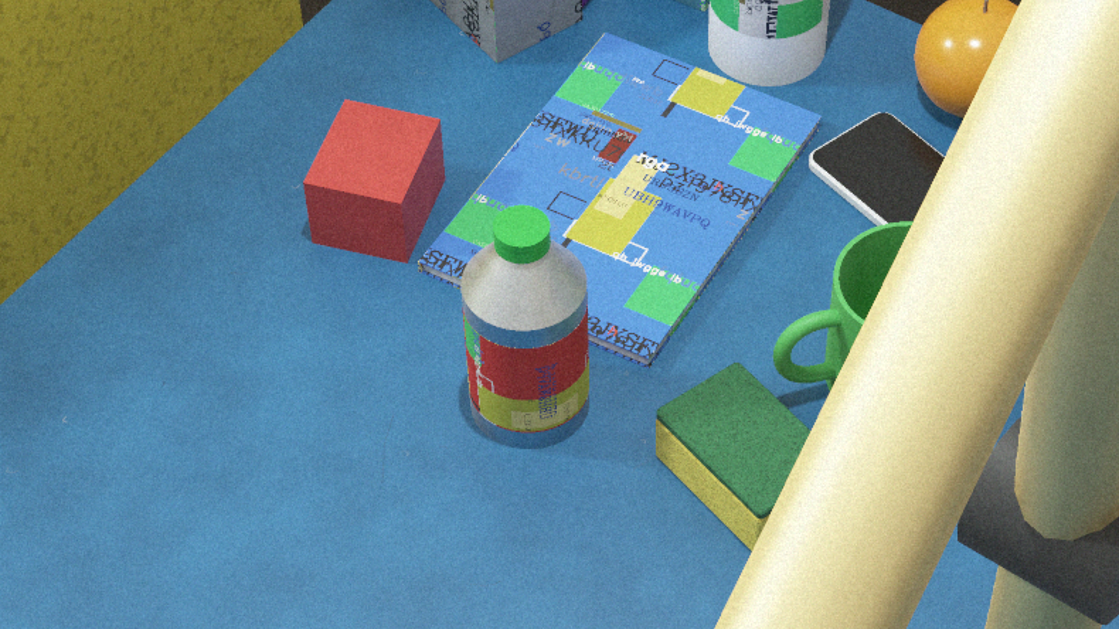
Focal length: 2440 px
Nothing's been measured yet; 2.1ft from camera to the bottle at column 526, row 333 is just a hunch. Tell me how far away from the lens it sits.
~4.2ft.

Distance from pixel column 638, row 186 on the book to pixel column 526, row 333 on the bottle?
~0.7ft.

